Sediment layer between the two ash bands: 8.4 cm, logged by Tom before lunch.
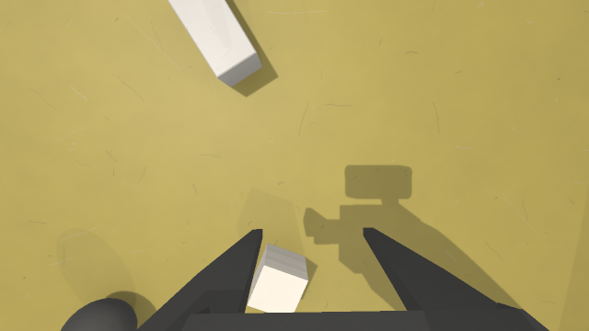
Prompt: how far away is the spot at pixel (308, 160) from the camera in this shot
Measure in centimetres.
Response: 23

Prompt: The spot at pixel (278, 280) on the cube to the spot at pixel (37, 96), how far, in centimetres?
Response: 25.9

